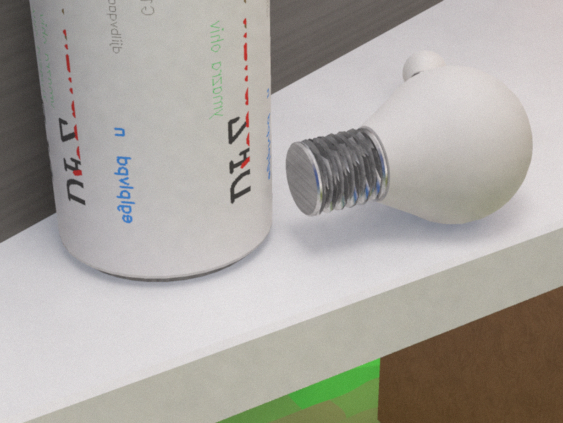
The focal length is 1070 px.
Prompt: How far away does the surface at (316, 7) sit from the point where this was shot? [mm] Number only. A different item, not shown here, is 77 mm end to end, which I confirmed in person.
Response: 489

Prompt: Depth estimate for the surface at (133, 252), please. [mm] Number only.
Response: 336

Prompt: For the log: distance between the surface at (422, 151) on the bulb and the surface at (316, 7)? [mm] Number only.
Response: 165

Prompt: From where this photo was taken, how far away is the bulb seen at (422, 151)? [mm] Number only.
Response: 344

